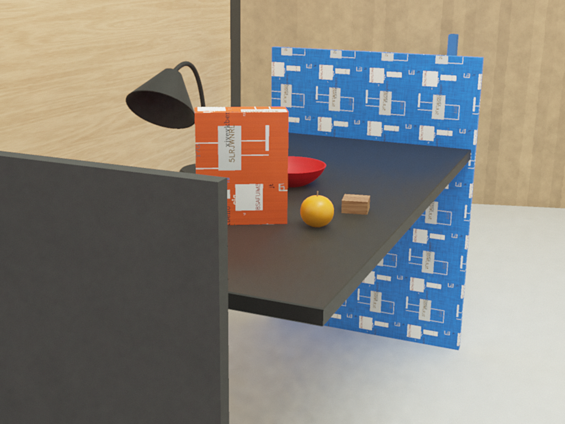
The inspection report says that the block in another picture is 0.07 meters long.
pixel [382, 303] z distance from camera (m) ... 2.47
